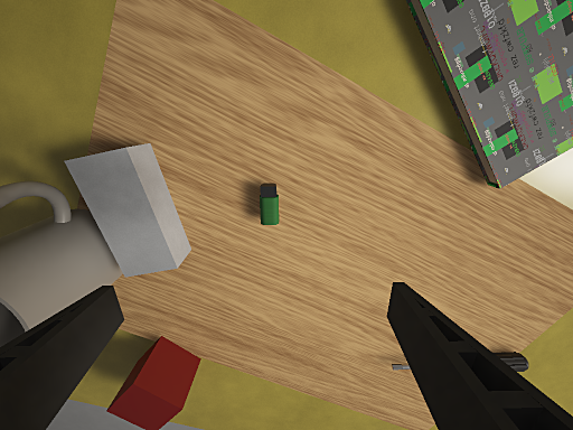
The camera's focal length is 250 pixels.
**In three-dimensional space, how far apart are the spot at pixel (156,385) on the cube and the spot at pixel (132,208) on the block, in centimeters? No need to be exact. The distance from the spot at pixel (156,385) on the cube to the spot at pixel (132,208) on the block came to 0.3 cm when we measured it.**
I think there's been a mix-up: it looks like 17 cm, not 0.3 cm.

